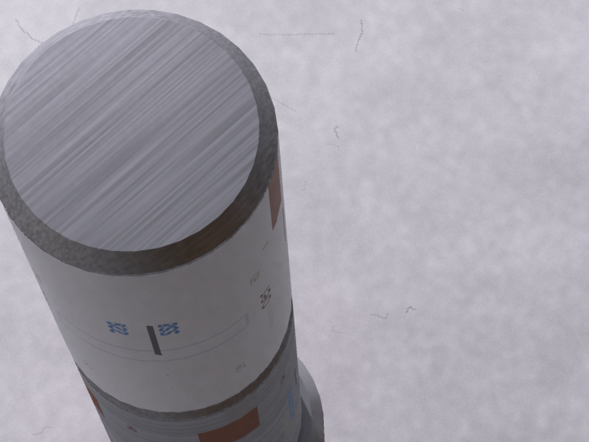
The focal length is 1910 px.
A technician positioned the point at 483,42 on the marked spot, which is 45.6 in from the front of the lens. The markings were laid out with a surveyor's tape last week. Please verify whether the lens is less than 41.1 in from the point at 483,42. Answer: no
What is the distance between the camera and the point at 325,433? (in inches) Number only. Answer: 42.2
